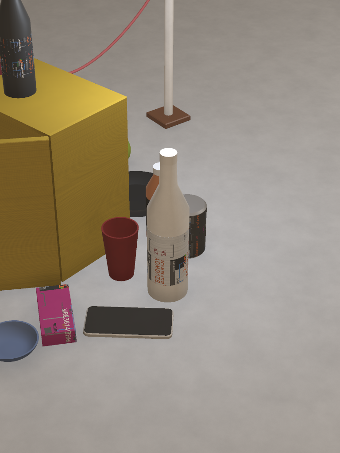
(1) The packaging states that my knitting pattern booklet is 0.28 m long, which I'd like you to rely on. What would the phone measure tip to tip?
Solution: Approx. 0.16 m.
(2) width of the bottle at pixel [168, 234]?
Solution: Approx. 0.07 m.
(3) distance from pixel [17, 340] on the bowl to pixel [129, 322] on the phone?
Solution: Approx. 0.2 m.
